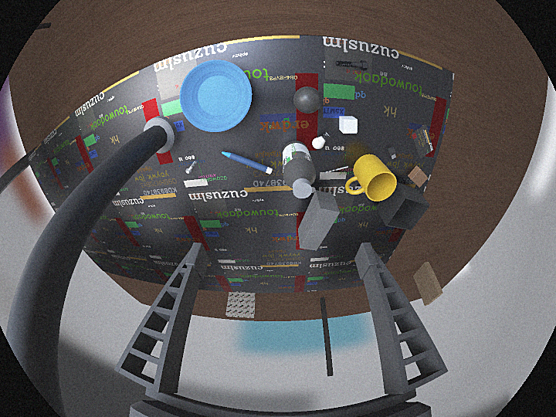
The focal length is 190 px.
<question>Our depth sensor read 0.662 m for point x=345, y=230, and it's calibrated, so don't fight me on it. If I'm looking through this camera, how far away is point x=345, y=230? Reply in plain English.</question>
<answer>The distance from the camera to point x=345, y=230 is 0.662 m.</answer>
